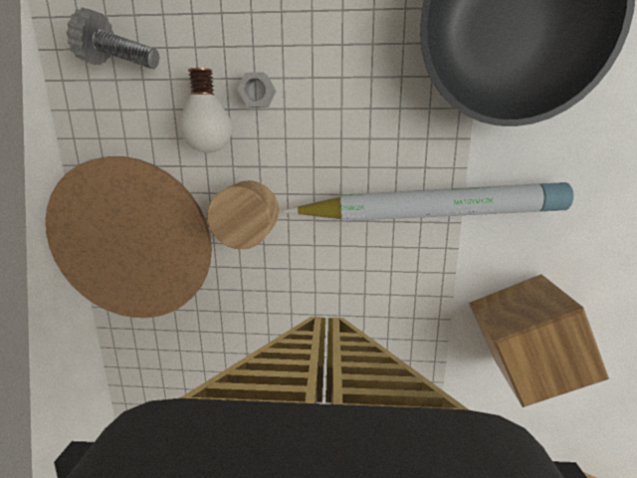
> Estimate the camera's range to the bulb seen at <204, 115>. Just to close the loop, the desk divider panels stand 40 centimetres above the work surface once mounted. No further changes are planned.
17.7 centimetres
